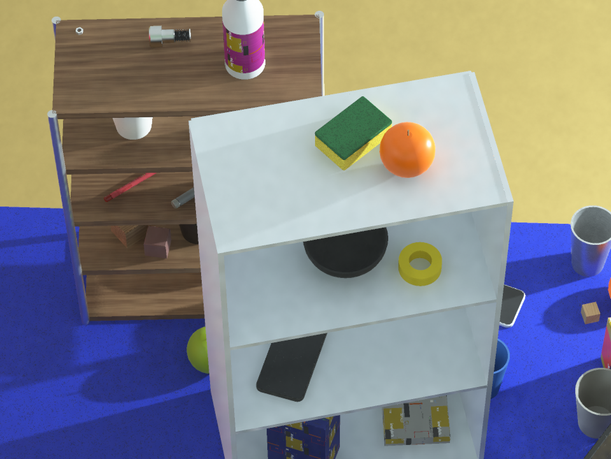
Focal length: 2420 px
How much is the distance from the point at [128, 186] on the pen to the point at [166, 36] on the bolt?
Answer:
0.31 meters
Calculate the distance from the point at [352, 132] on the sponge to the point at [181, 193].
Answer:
0.58 meters
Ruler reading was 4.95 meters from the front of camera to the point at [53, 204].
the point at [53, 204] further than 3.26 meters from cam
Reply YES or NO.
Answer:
YES
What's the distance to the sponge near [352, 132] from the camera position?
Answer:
3.16 meters
